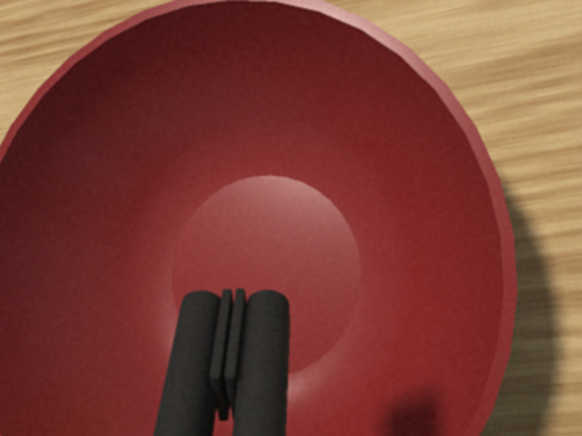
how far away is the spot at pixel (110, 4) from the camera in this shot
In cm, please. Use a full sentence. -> The depth of the spot at pixel (110, 4) is 23.8cm.
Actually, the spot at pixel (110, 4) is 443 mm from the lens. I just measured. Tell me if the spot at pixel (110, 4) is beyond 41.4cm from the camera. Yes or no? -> Yes.
